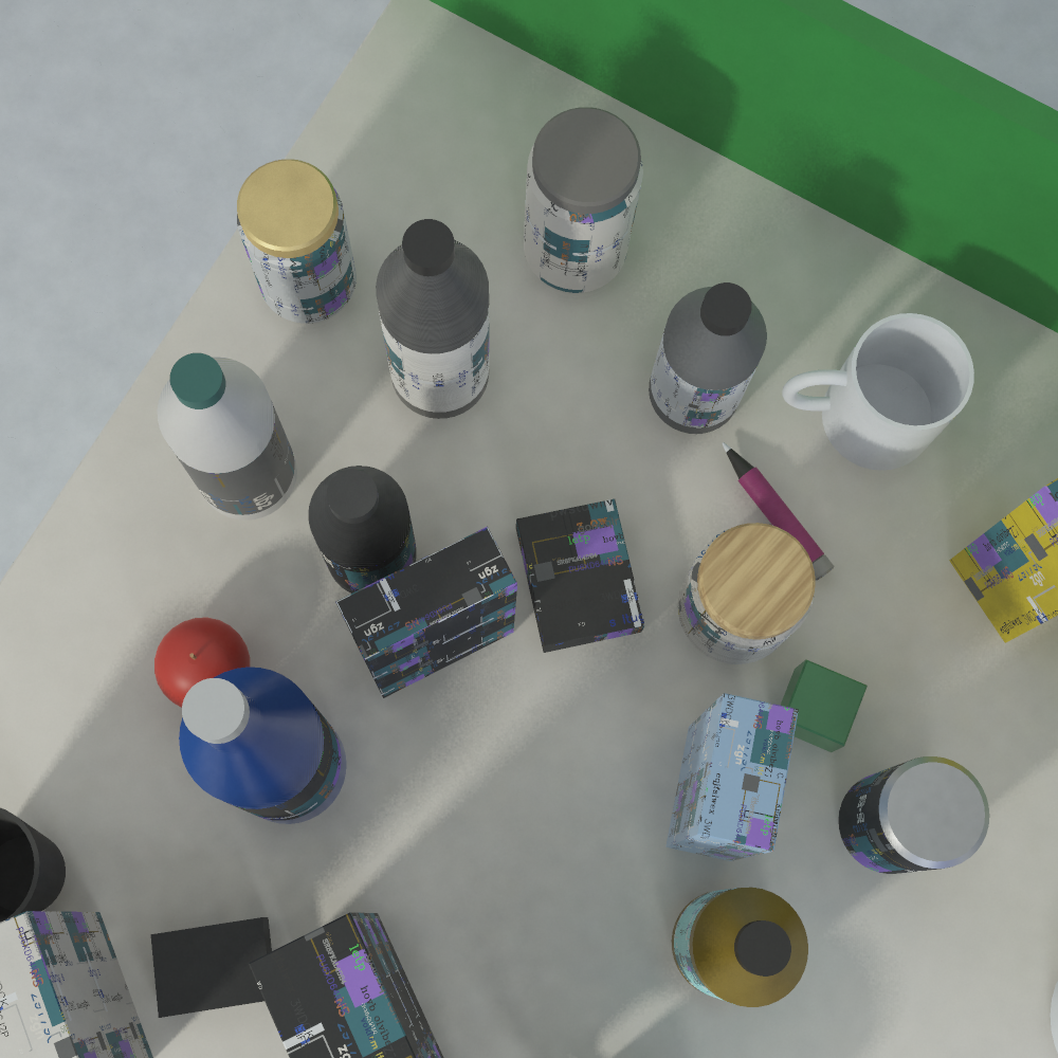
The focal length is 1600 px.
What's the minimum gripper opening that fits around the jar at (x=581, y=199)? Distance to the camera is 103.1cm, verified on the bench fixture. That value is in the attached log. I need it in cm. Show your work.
Depth ~ 103.1 cm (your figure)
Opposite edges: (526, 192), (636, 207)
Size in pixels = sqrt((636 - 526)**2 + (207 - 192)**2) = 111 px
Actual size = depth * size in pixels / focal length = 103.1 * 111 / 1600 = 7.2 cm
